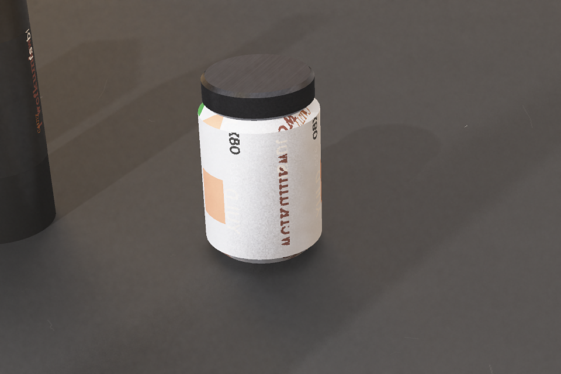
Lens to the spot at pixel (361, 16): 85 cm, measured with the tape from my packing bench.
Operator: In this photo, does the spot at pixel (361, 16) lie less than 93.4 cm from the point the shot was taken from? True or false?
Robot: true
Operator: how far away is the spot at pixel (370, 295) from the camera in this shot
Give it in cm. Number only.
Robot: 50.2
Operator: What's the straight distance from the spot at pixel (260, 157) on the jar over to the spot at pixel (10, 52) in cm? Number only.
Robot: 12.8
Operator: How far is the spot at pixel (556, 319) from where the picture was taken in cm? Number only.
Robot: 48.1
